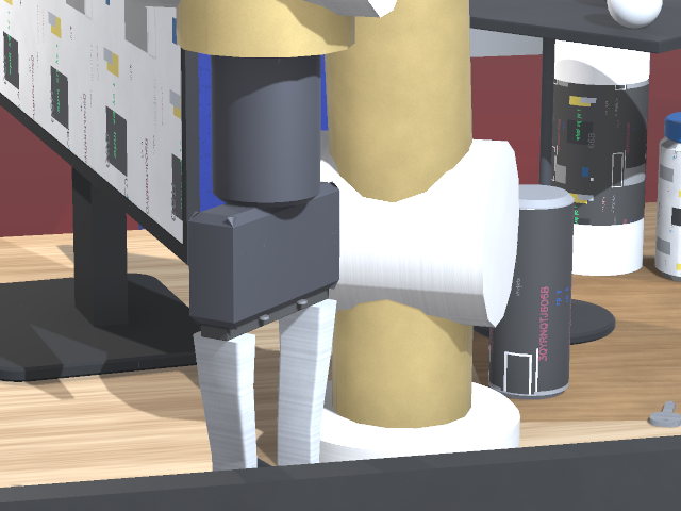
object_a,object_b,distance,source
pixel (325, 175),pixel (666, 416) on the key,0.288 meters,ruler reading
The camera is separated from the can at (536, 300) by 1.549 meters.
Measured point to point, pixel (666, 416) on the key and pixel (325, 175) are 0.288 meters apart.
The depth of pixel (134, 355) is 1.627 meters.
